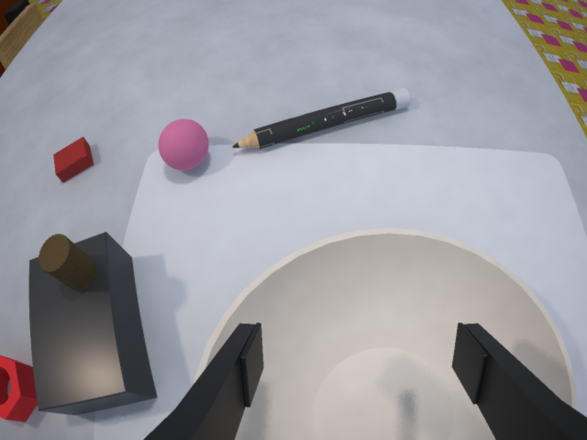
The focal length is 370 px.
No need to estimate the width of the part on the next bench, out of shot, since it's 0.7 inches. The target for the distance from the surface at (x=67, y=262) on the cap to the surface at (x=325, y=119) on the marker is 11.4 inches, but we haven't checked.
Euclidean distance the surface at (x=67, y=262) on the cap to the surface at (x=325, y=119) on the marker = 7.5 inches
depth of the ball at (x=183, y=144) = 9.2 inches
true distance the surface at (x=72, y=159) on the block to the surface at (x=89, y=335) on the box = 6.2 inches
